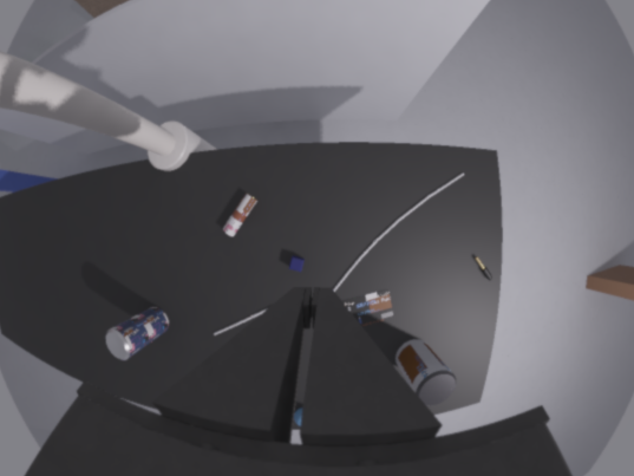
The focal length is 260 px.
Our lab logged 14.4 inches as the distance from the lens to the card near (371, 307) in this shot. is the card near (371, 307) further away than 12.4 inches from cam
Yes.
